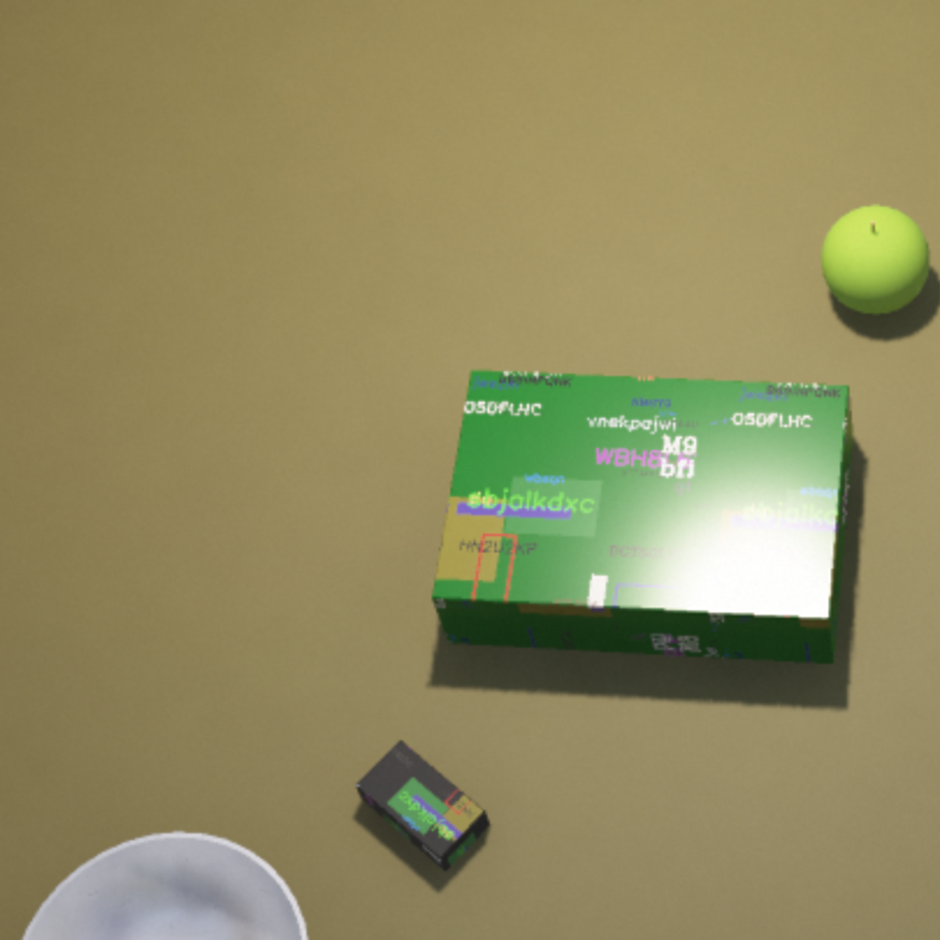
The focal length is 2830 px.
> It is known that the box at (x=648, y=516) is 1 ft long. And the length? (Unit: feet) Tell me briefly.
It's 1 ft long.
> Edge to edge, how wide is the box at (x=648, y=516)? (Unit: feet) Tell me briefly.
0.7 ft wide.
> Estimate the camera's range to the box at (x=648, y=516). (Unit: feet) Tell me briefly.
That's 7.1 ft.
